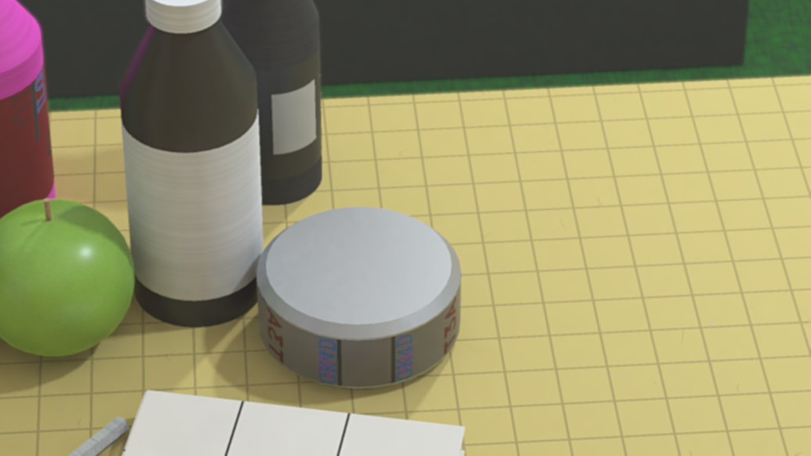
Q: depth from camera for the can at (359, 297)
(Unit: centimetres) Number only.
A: 113.1
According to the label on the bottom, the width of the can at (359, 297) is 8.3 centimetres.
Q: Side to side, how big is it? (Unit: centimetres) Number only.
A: 8.3
